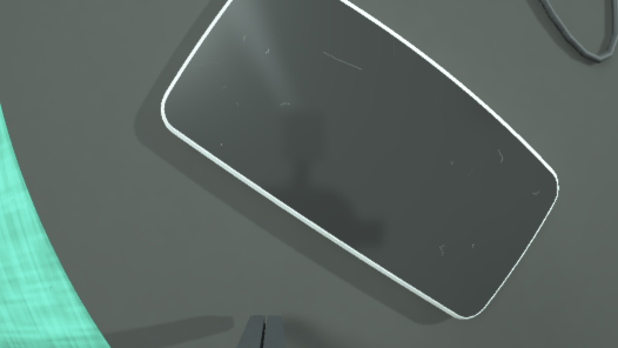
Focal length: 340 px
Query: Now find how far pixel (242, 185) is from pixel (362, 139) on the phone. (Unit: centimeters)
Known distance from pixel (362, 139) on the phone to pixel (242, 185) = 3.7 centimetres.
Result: 3.7 centimetres
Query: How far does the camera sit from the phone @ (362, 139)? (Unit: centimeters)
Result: 9.1 centimetres
